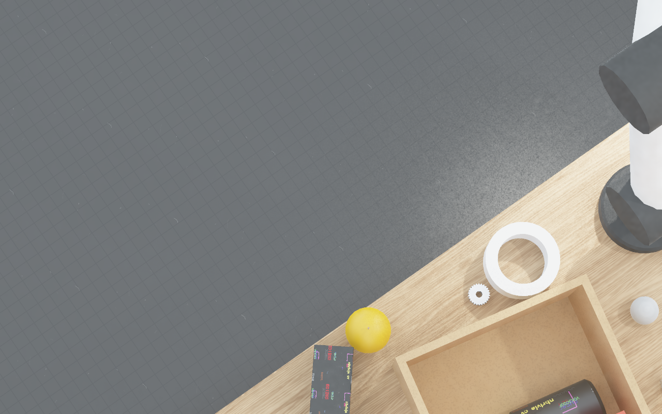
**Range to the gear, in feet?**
9 feet

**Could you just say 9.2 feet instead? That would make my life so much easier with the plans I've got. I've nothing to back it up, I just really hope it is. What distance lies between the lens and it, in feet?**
9 feet

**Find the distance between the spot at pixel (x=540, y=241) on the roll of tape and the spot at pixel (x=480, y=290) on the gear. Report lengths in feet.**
0.4 feet

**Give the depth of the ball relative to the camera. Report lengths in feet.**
8.9 feet

